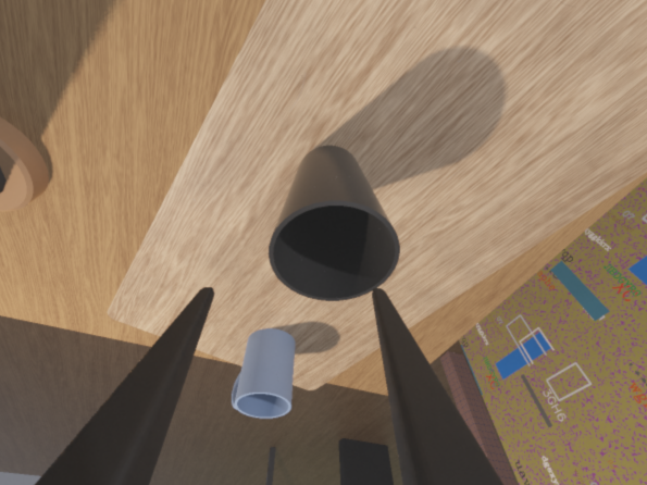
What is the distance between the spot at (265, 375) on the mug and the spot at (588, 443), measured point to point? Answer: 19.4 in
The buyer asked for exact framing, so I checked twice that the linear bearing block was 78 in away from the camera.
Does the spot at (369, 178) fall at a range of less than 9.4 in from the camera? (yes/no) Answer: No
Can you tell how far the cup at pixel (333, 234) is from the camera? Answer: 10.3 in
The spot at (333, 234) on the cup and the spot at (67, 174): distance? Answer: 9.9 in
